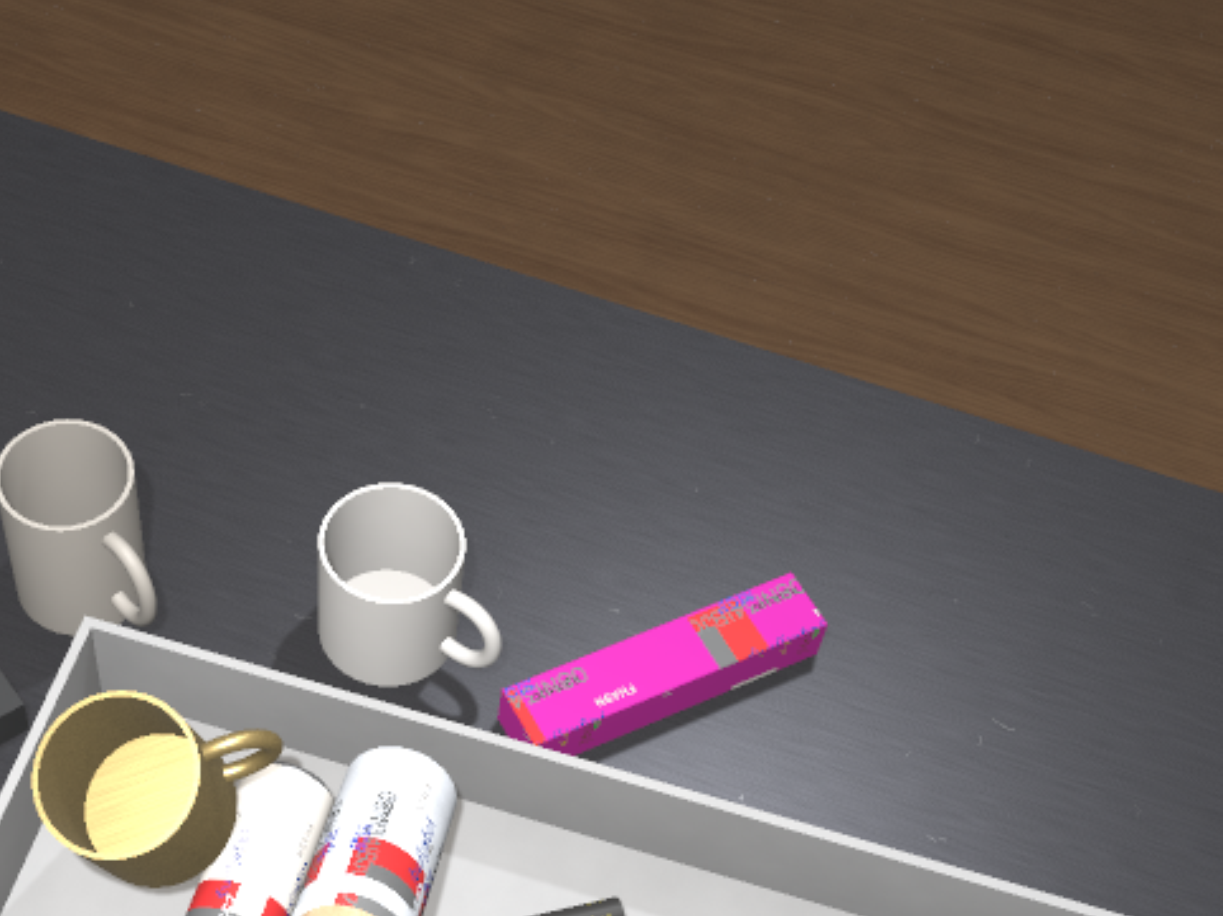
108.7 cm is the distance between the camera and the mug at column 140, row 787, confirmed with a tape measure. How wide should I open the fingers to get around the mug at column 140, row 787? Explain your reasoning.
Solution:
Depth = 108.7 cm (from the question)
Endpoints: (53, 720), (232, 827)
Span in the image = √((232 − 53)² + (827 − 720)²) = 209 px
Focal length ≈ 2110 px
Real span = depth × span in the image ÷ focal length = 108.7 × 209 ÷ 2110 = 10.8 cm
